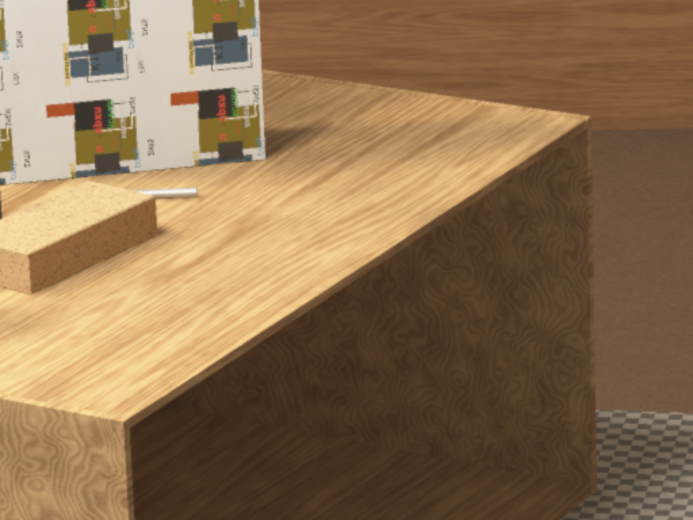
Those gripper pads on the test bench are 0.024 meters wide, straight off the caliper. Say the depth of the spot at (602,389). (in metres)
Looks like 4.92 meters.
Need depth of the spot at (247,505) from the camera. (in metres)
It's 2.85 meters away.
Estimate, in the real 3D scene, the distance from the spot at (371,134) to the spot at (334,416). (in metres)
Around 0.25 meters.
